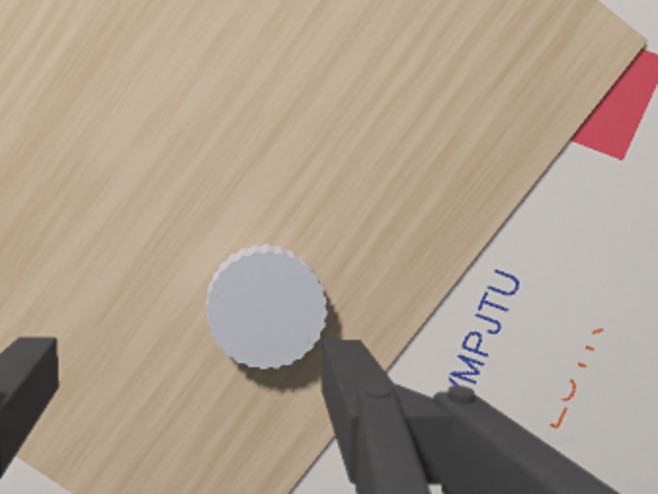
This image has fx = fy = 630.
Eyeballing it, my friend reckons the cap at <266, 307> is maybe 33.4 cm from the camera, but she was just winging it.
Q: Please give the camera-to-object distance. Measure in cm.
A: approximately 24.2 cm
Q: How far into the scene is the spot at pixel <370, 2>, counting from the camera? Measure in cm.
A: approximately 24.1 cm
